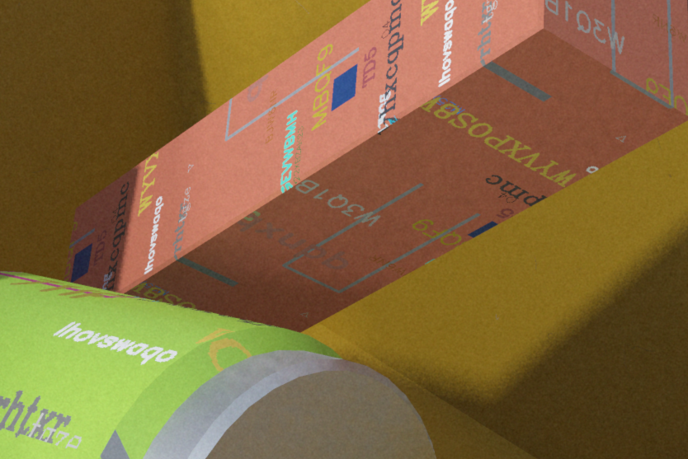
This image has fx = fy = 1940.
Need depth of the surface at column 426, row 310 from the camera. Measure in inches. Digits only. 25
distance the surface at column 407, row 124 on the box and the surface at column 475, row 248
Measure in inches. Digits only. 7.8
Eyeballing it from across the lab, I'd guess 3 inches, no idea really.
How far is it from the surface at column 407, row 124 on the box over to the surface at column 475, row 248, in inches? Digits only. 7.8
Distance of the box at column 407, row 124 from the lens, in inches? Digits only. 16
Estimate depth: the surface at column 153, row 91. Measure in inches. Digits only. 26
